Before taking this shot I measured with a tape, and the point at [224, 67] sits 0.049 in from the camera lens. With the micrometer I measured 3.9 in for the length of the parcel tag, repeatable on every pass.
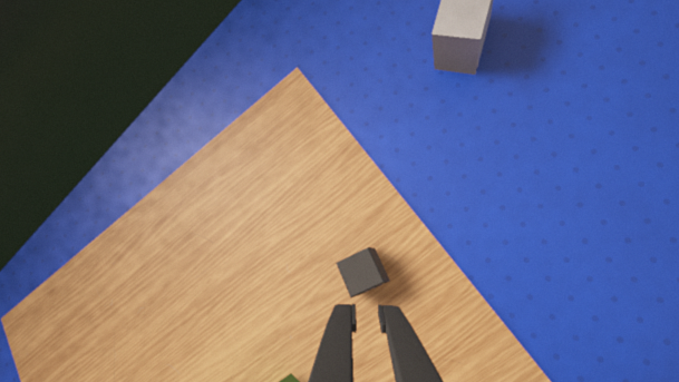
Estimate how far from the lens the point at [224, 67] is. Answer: I think there's been a mix-up: it looks like 14.3 in, not 0.049 in.
